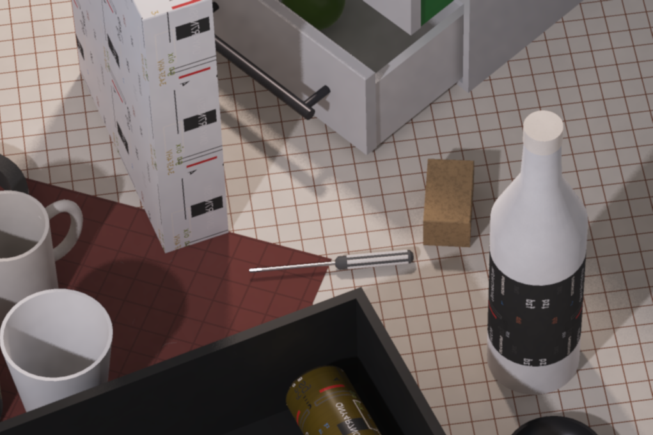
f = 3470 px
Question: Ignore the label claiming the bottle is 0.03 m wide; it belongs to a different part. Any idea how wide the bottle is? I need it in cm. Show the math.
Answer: Distance from the camera ≈ 271.2 cm
Endpoints: (489, 251), (585, 254)
Apparent size = √((585 - 489)² + (254 - 251)²) = 96 px
True size = distance from the camera × apparent size / focal length = 271.2 × 96 / 3470 = 7.5 cm
